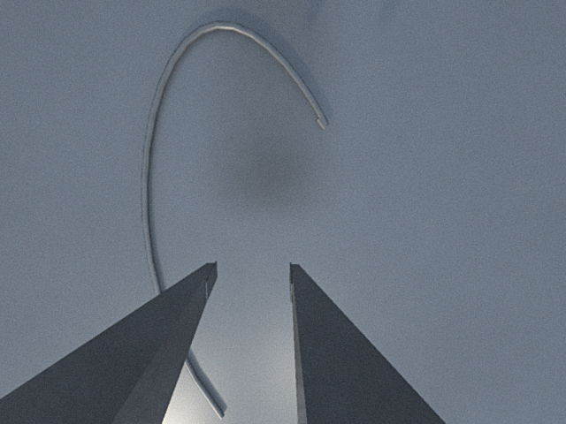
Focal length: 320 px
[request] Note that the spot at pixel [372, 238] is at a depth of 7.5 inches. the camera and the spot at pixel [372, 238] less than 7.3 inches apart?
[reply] no
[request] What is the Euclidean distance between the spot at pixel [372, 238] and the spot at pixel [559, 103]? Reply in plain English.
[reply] The straight-line distance between the spot at pixel [372, 238] and the spot at pixel [559, 103] is 4.8 inches.
